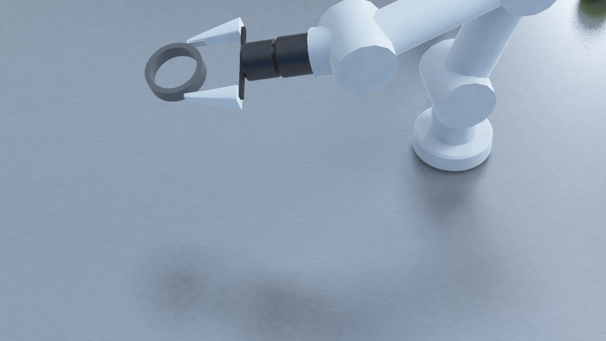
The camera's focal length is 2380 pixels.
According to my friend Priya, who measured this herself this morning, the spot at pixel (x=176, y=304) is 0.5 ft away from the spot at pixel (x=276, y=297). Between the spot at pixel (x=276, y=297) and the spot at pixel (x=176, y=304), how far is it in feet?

0.5 ft.

